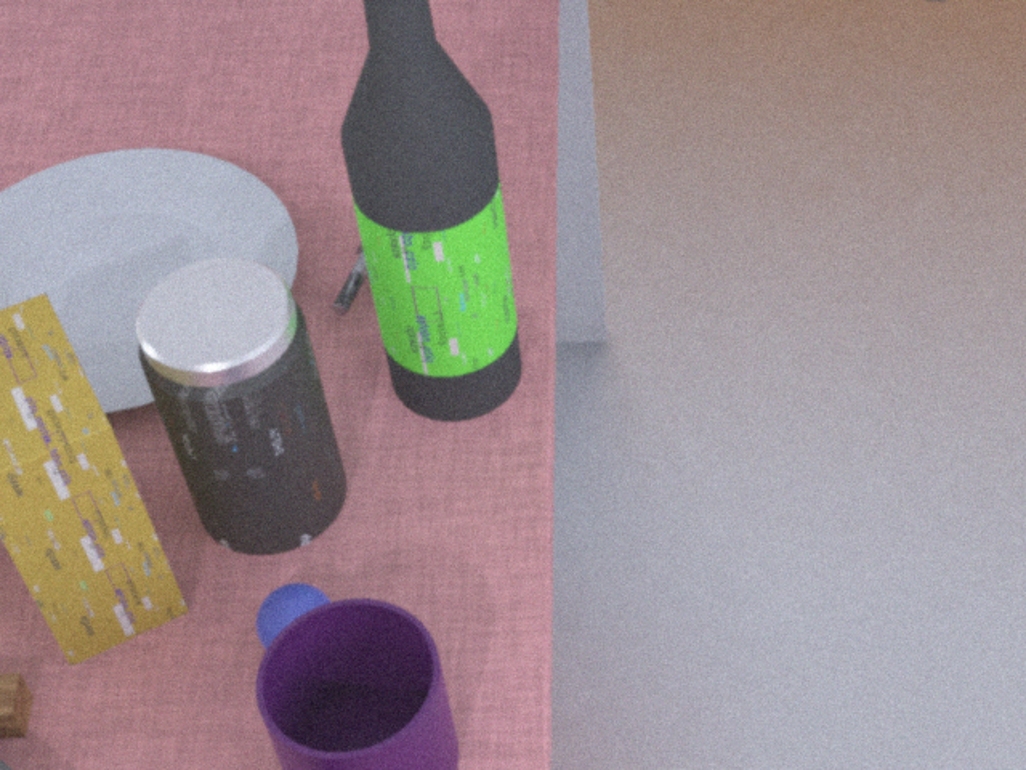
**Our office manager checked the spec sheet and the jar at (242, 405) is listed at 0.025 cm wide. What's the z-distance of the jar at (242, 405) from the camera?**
The camera is 80.6 cm from the jar at (242, 405).

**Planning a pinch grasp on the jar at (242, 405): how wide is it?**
0.025 cm can't be right. It looks like about 7.7 cm.

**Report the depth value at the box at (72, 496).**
It's roughly 78 cm from the lens.

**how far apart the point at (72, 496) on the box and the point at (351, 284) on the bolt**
I'd say 27.4 cm.

